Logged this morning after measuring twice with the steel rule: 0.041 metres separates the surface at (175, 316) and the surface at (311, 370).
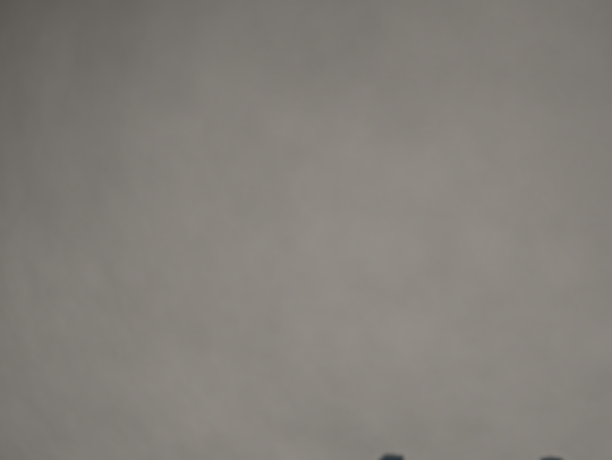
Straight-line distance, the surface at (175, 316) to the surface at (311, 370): 0.041 metres.
